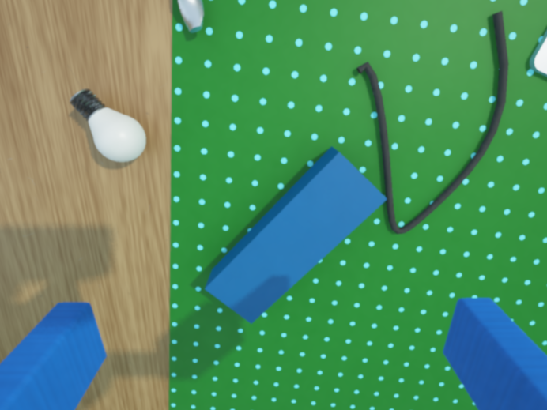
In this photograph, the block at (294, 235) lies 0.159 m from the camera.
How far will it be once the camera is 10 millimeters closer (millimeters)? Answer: 149 millimeters
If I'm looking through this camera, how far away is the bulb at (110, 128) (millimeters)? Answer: 142 millimeters
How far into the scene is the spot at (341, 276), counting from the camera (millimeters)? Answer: 191 millimeters
